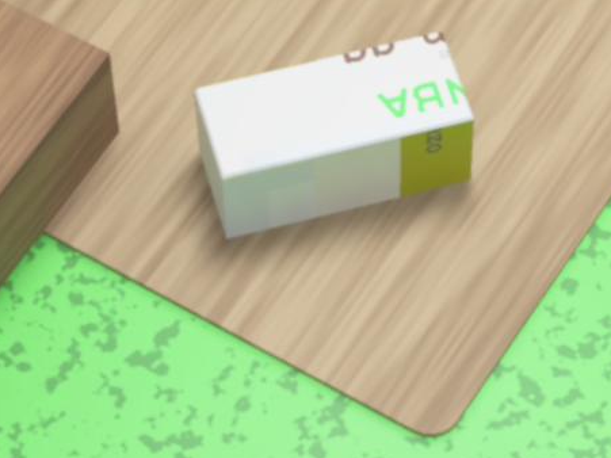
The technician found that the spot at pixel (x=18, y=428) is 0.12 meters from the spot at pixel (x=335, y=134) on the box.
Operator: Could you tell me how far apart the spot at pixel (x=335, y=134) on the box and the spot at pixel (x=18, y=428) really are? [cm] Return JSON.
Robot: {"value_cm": 12}
